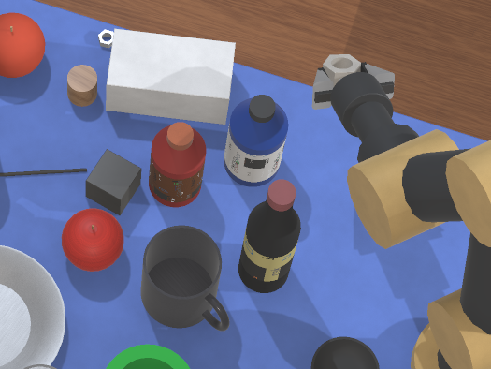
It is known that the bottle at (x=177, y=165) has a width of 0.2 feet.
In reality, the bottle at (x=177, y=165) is 0.2 feet wide.
